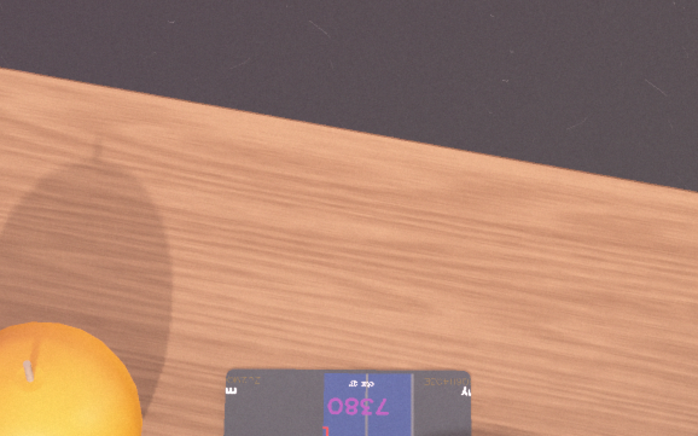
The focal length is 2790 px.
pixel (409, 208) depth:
101.6 cm
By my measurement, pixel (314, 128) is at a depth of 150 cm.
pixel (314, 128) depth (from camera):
150 cm
